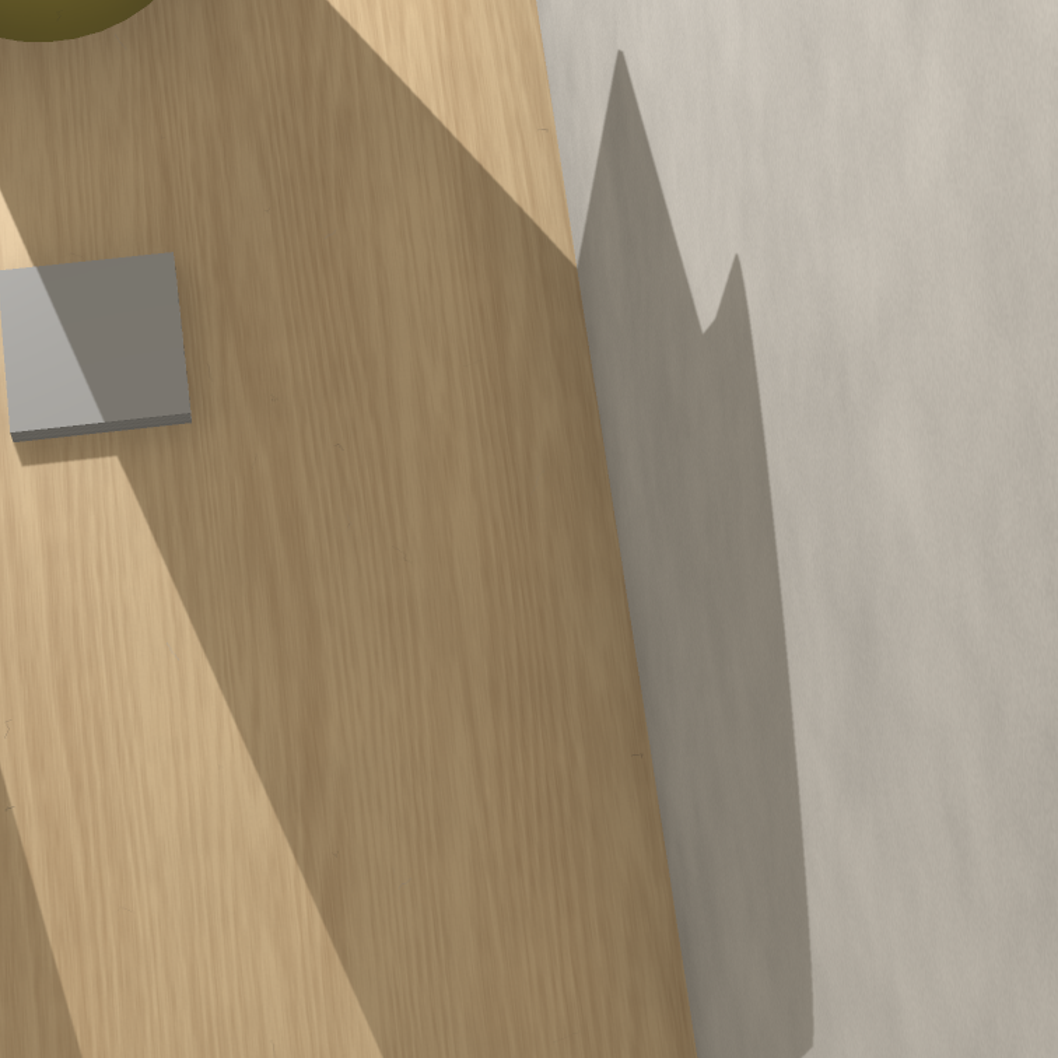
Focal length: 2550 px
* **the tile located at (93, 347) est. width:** 47mm.
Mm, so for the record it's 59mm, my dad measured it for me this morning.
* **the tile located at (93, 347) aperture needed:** 59mm.
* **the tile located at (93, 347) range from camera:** 843mm.
